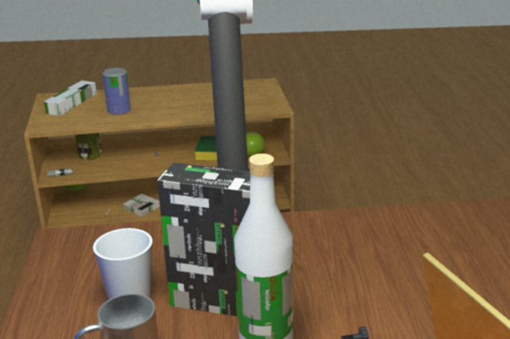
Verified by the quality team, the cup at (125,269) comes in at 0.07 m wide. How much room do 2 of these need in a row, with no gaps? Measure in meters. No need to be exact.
0.14 m.
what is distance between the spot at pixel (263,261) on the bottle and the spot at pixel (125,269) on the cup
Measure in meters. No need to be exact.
0.23 m.
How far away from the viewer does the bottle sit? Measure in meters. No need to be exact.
0.87 m.
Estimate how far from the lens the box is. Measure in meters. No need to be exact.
0.98 m.
